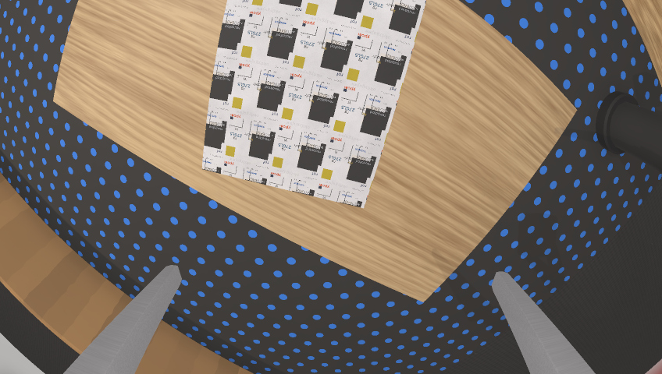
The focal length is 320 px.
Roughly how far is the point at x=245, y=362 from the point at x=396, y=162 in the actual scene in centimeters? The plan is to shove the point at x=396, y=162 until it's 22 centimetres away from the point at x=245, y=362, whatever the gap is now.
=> Between the point at x=245, y=362 and the point at x=396, y=162, the distance is 48.6 centimetres.
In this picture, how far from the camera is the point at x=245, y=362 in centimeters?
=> Seen from the camera, the point at x=245, y=362 lies at a depth of 54.6 centimetres.
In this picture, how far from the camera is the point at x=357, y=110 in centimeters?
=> The distance from the camera to the point at x=357, y=110 is 34.1 centimetres.
